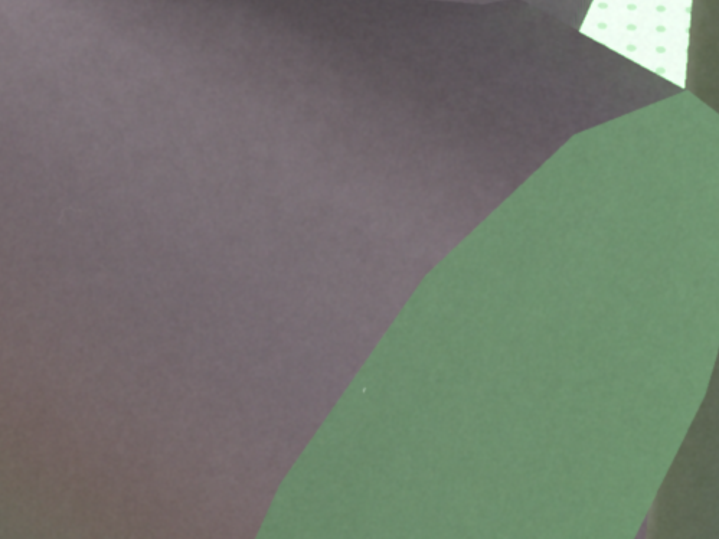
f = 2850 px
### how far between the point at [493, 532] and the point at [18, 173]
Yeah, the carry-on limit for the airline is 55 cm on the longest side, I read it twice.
Taking depth into account, the point at [493, 532] and the point at [18, 173] are 5 cm apart.

